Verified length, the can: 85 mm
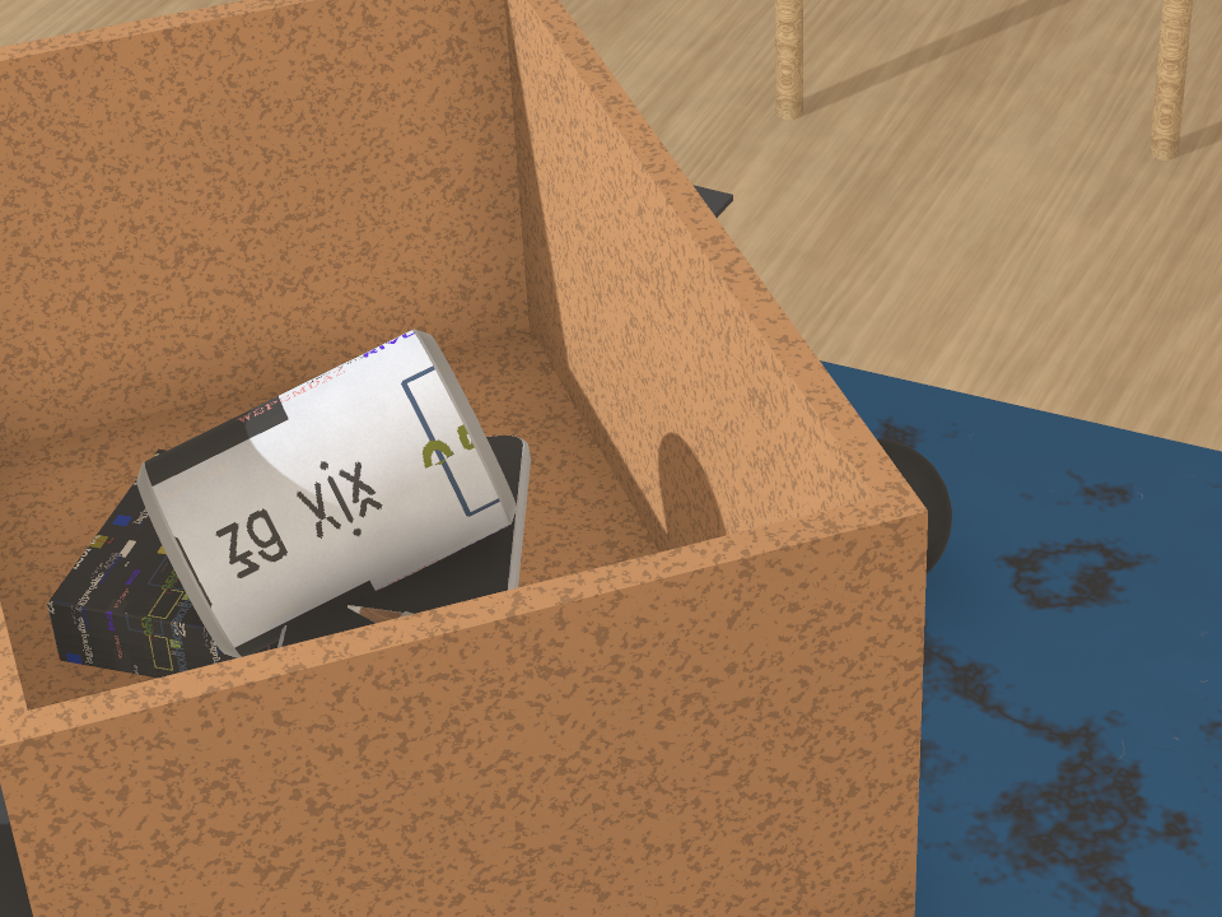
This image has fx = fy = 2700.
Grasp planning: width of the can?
56 mm

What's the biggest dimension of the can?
85 mm

